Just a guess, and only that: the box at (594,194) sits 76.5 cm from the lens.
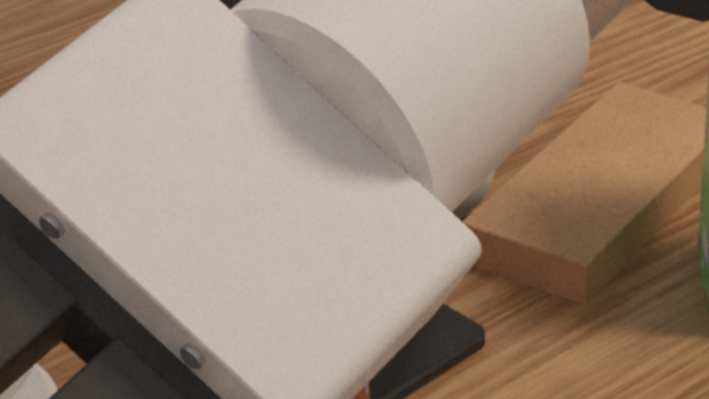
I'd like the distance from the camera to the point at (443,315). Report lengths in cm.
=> Maybe 94.5 cm.
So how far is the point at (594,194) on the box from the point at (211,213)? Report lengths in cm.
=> Roughly 64.7 cm in a straight line.
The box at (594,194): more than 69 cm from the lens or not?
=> Yes.
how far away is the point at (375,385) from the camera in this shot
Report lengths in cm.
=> It's 90.3 cm away.
